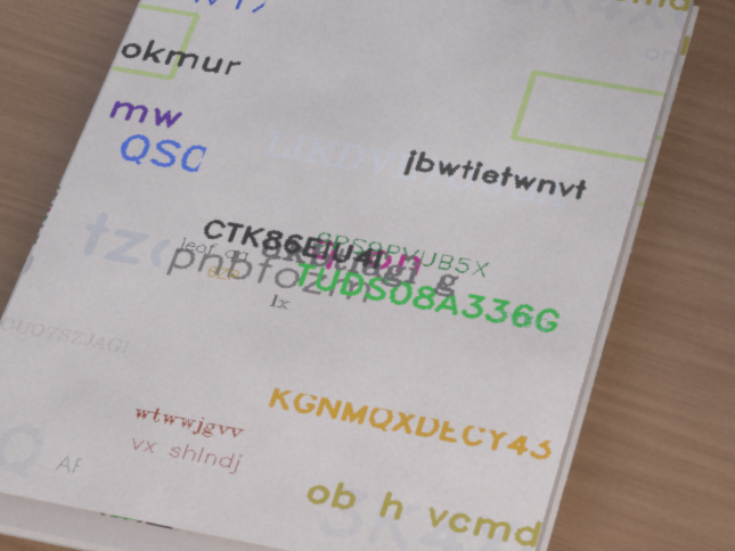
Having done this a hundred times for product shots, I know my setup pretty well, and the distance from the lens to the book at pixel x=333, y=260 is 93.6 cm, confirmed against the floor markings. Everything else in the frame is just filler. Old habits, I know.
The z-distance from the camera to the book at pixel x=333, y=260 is 93.6 cm.
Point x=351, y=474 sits 88.7 cm from the camera.
